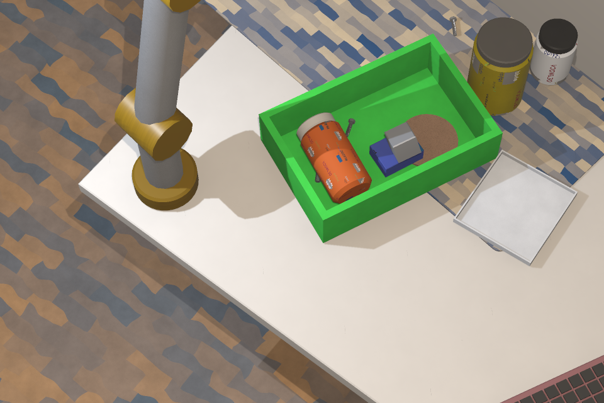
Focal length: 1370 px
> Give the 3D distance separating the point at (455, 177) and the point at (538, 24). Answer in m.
0.7
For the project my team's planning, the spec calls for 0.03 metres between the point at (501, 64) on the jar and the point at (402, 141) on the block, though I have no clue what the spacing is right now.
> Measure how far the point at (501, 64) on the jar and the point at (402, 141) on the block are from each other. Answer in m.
0.18
